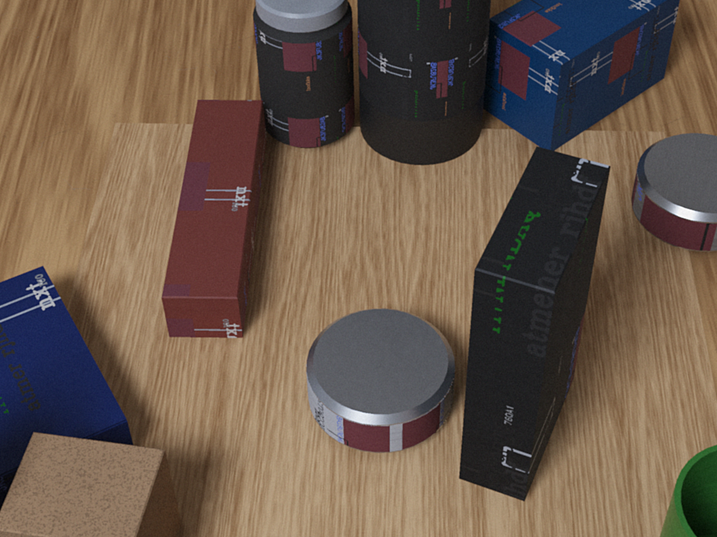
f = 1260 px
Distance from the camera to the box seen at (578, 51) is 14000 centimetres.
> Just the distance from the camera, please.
About 83.7 centimetres, going by the photo. Is 14000 centimetres a typo?
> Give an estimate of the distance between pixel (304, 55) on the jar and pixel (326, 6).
3.5 centimetres
